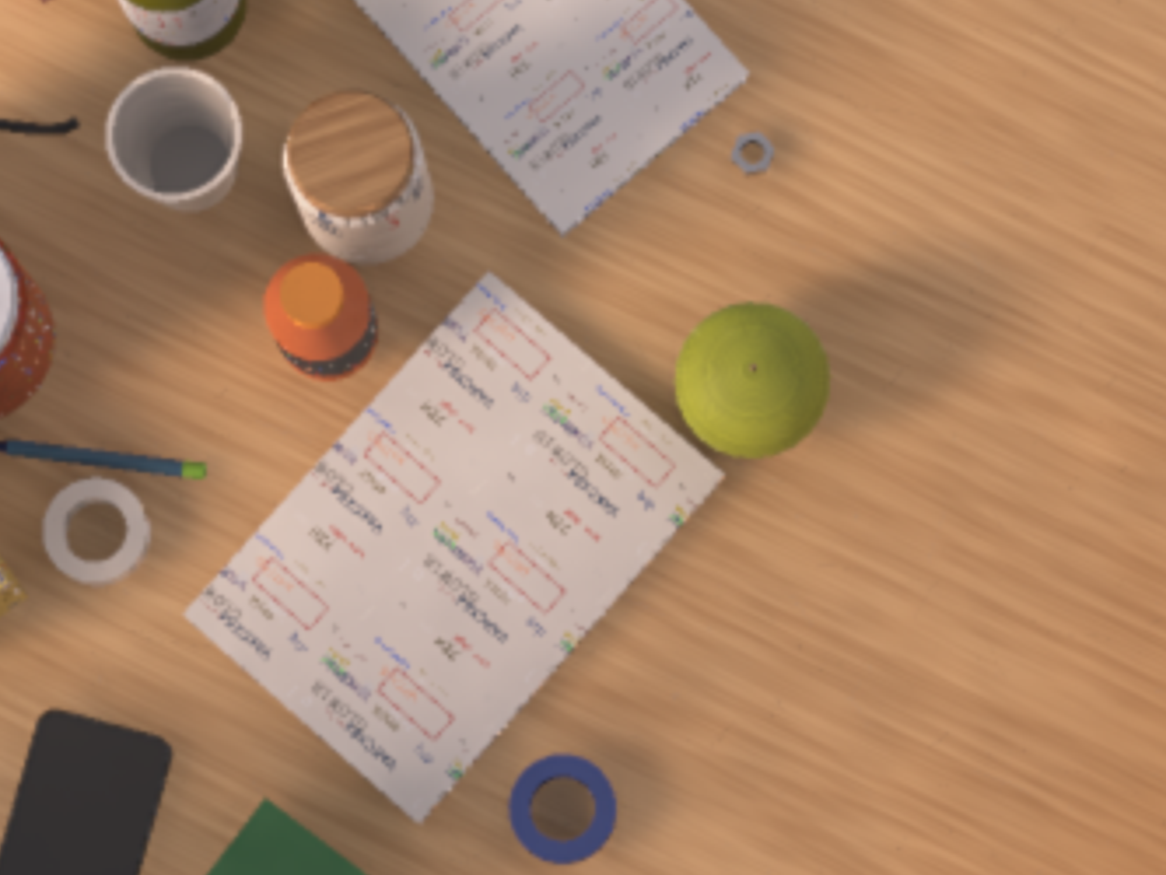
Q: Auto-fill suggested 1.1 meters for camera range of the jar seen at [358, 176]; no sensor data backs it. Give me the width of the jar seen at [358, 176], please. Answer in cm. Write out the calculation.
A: Distance ≈ 252.8 cm
Endpoints: (298, 206), (417, 147)
Apparent size = sqrt((417 - 298)^2 + (206 - 147)^2) = 133 px
Focal length ≈ 5310 px
Physical size = distance * apparent size / focal length = 252.8 * 133 / 5310 = 6.3 cm
